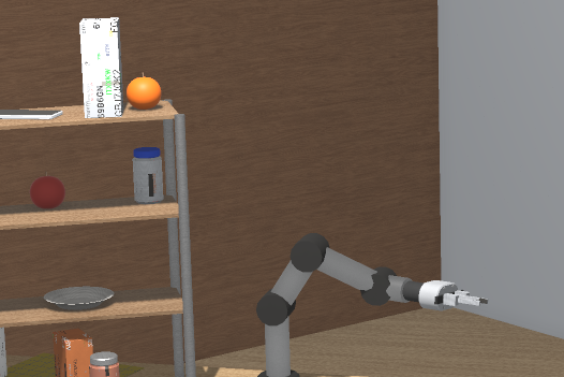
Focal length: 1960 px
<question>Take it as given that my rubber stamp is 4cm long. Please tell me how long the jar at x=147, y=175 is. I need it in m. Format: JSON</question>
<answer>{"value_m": 0.12}</answer>
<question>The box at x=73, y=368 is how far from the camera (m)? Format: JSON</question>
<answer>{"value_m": 4.05}</answer>
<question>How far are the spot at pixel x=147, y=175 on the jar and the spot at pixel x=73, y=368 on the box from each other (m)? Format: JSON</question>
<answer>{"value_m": 0.43}</answer>
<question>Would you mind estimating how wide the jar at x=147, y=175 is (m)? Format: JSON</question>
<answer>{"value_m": 0.06}</answer>
